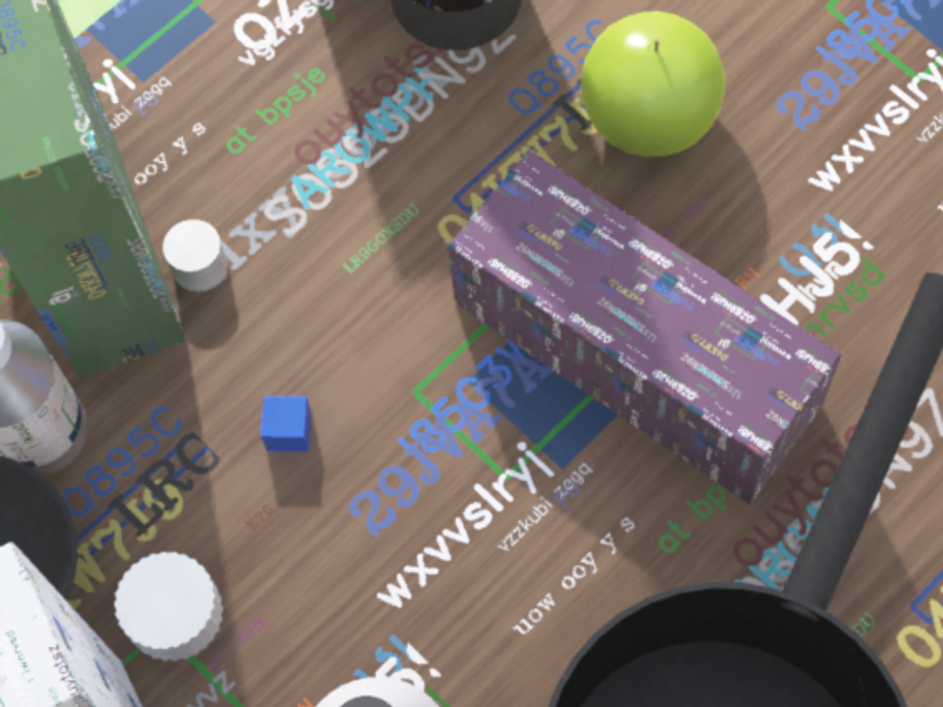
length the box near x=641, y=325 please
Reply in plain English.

The overall length of the box near x=641, y=325 works out to 198 millimeters.

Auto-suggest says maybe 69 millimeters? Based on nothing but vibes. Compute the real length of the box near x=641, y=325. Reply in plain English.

The overall length of the box near x=641, y=325 works out to 198 millimeters.

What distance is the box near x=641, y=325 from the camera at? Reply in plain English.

The depth at the box near x=641, y=325 is 949 millimeters.

